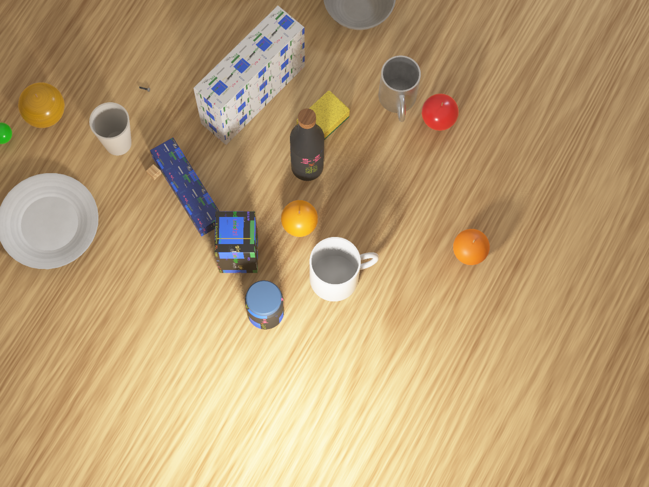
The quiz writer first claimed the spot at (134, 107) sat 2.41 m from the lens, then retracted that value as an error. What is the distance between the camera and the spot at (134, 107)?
2.33 m
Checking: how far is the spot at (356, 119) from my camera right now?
2.32 m
